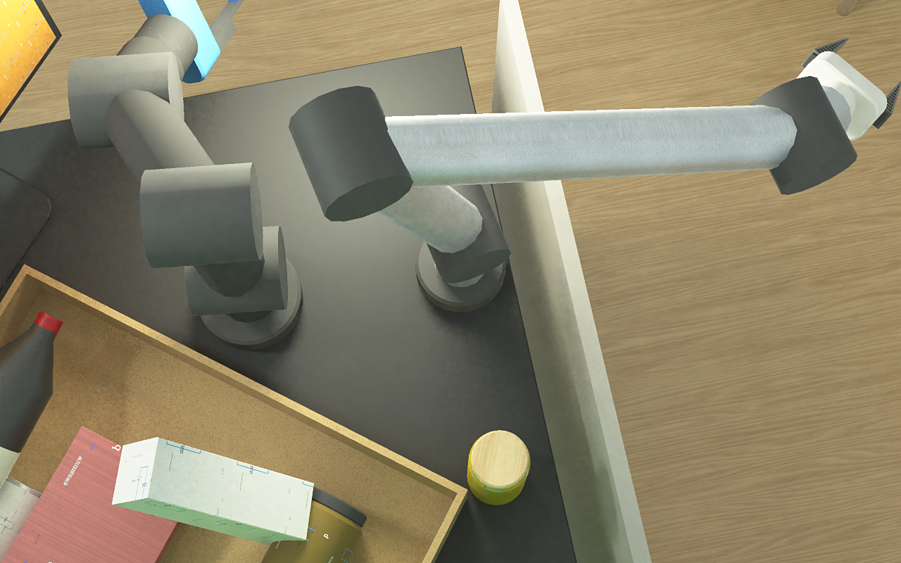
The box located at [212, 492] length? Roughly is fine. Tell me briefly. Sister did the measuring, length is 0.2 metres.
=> I'll go with the given 0.2 metres.
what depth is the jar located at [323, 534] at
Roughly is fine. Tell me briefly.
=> 1.5 metres.
